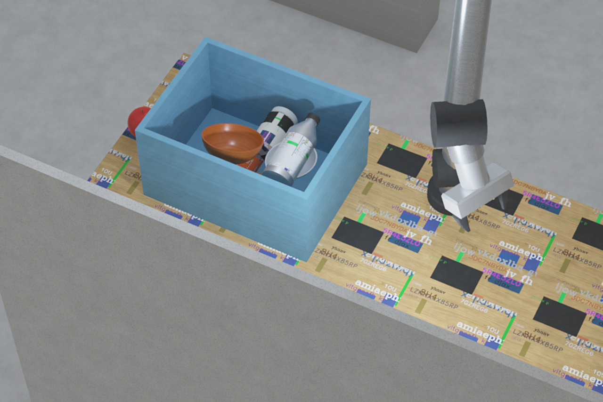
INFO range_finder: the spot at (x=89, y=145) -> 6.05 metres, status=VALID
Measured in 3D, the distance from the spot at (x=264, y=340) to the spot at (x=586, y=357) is 0.97 metres.
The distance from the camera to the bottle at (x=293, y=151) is 4.23 metres.
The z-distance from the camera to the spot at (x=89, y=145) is 6.05 metres.
